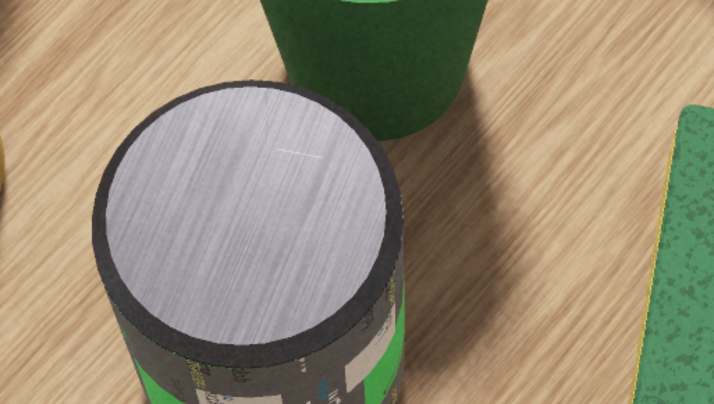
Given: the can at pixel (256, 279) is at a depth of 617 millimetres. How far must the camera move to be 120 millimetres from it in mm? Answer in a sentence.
That would be 497 millimetres.

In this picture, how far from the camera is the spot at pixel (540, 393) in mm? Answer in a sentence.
In camera coordinates, the spot at pixel (540, 393) has a depth of 753 millimetres.

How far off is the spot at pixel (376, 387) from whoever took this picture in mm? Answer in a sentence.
In camera coordinates, the spot at pixel (376, 387) has a depth of 692 millimetres.

